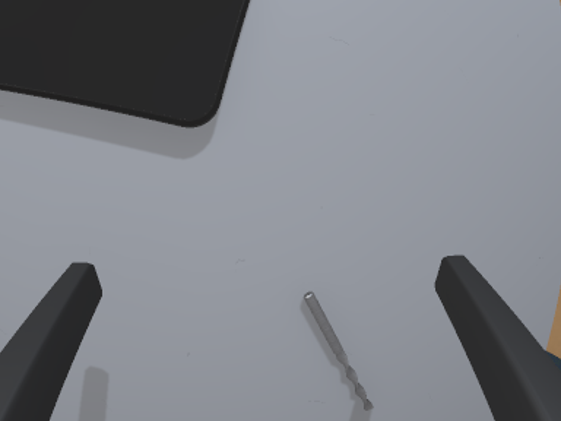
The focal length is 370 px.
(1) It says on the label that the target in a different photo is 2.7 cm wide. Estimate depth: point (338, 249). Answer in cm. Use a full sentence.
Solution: The range from the camera to point (338, 249) is 14.3 cm.
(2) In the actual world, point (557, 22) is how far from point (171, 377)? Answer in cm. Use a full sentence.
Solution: Measured in 3D, the distance from point (557, 22) to point (171, 377) is 26.4 cm.
